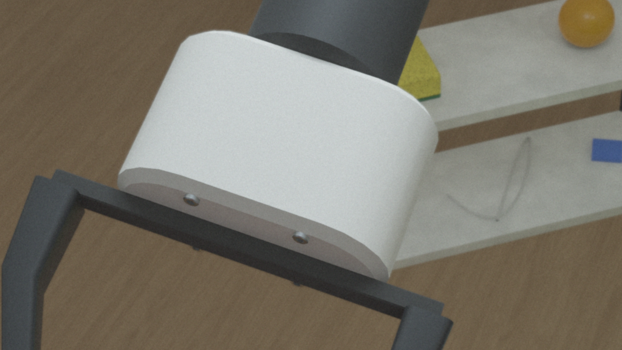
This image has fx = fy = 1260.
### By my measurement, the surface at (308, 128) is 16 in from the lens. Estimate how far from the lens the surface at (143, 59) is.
about 97.4 in

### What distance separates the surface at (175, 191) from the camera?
about 15.8 in

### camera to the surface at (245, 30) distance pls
about 99.3 in

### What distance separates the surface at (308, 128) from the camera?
16 in

